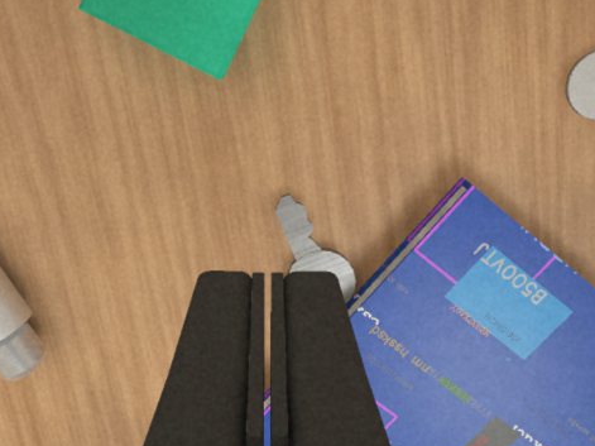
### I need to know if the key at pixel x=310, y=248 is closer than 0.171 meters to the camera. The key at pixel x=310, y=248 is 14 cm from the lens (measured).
yep

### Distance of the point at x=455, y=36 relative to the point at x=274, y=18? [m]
0.036

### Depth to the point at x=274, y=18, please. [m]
0.127

